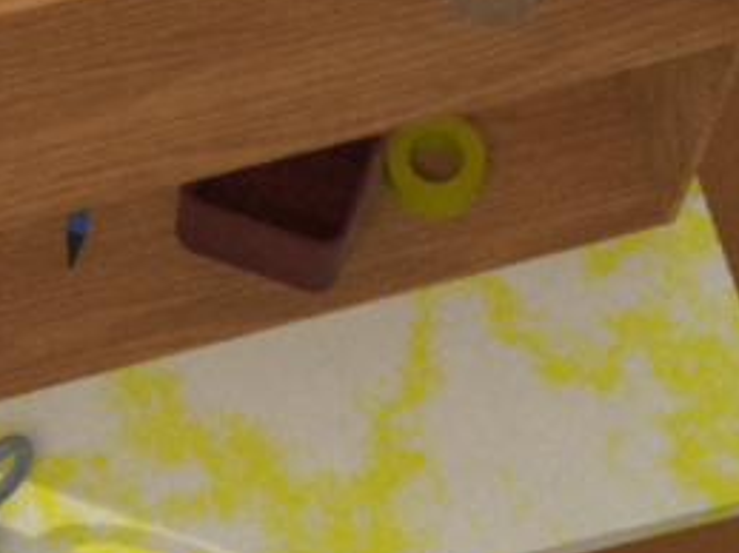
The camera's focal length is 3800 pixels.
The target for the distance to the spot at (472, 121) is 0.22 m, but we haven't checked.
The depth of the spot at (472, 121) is 2.16 m.
